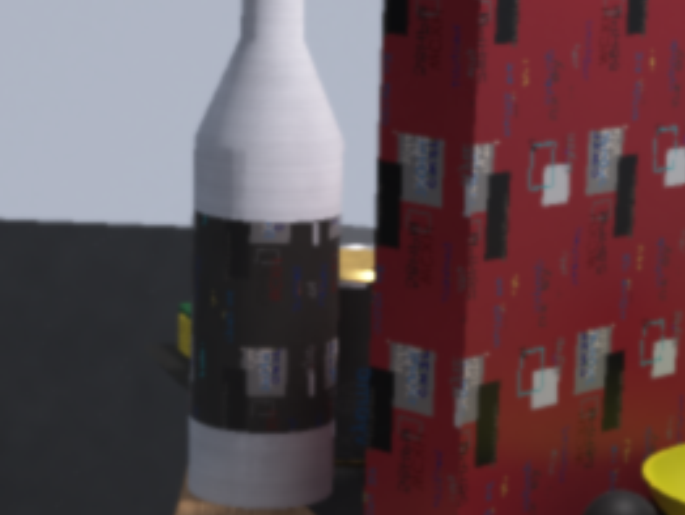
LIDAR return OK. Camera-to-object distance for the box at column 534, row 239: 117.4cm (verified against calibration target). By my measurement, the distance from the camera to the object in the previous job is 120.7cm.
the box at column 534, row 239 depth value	117.4cm
